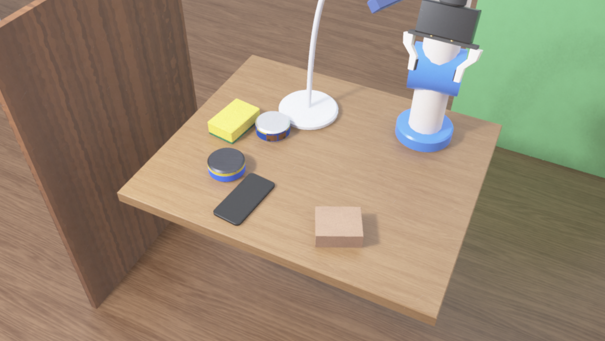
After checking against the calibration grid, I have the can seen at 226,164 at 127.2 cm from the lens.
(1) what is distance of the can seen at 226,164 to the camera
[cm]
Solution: 127.2 centimeters
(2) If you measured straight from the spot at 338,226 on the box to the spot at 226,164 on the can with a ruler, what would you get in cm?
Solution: 30.3 centimeters
